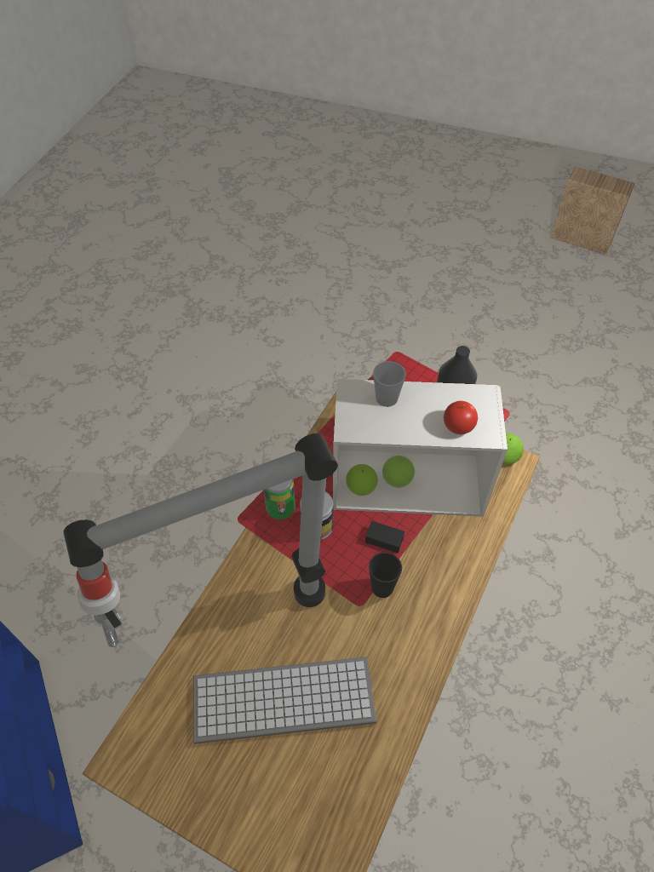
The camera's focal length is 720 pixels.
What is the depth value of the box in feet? Approx. 5.4 feet.
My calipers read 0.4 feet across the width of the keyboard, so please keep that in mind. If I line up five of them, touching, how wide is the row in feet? 2 feet.
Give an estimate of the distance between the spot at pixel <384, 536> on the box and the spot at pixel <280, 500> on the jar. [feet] Approx. 0.8 feet.
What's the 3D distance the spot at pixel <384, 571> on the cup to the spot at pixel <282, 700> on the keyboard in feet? Approx. 1.1 feet.
